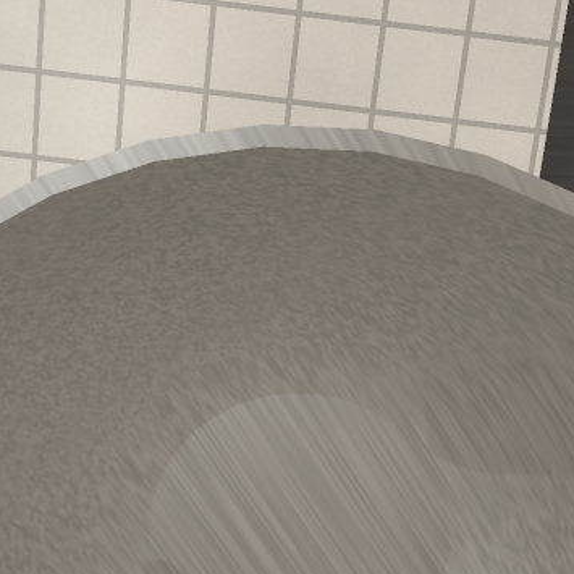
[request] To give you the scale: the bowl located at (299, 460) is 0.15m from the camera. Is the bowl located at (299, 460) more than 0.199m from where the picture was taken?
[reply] No
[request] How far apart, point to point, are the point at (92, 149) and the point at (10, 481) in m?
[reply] ~0.078m
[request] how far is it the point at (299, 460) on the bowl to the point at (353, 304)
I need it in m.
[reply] ~0.044m
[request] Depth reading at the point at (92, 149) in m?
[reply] ~0.149m
